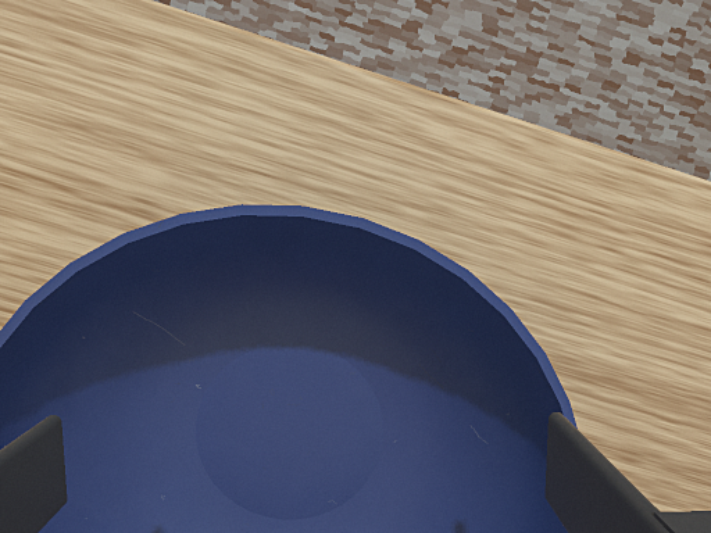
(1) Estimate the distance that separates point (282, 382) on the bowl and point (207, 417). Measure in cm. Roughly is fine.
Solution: about 3 centimeters
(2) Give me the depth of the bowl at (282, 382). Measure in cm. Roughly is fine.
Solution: about 22 centimeters
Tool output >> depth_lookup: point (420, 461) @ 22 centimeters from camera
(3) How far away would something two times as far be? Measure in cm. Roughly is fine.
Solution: 44 centimeters
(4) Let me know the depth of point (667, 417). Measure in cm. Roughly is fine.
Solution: about 23 centimeters
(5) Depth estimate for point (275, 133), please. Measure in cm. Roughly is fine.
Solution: about 21 centimeters
